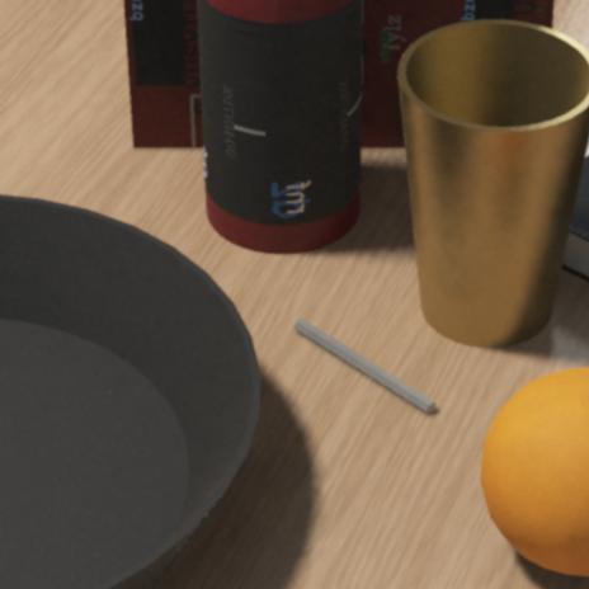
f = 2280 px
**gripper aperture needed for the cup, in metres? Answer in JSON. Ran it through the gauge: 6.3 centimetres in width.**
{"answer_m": 0.063}

